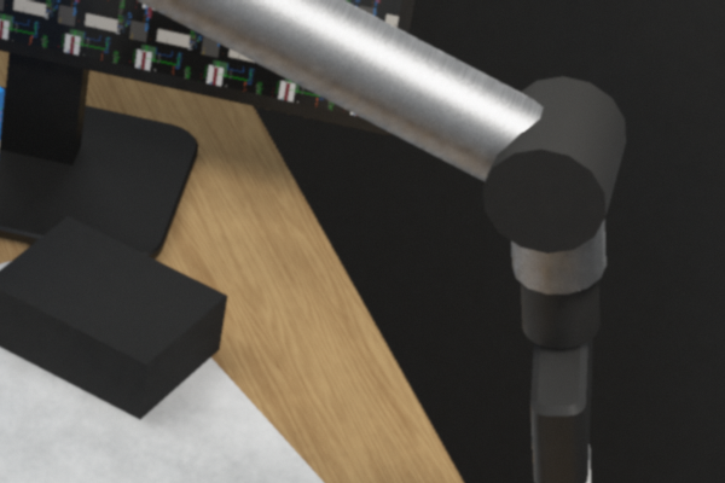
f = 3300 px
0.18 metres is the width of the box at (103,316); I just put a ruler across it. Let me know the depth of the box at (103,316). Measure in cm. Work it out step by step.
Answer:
Real span = 18.0 cm (from the question)
Endpoints: (6, 265), (200, 366)
Span in pixels = √((200 - 6)² + (366 - 265)²) = 219 px
Depth = focal length × real span / span in pixels = 3300 × 18.0 / 219 = 271.2 cm
